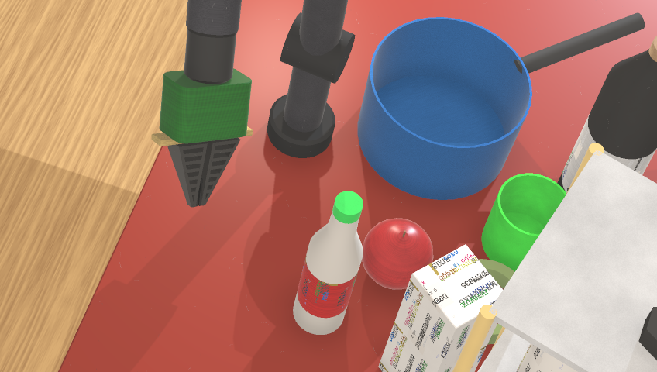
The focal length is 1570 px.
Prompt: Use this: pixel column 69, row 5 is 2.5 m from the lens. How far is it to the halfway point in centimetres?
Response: 125 centimeters

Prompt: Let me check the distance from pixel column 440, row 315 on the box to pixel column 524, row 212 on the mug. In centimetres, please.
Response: 28 centimeters

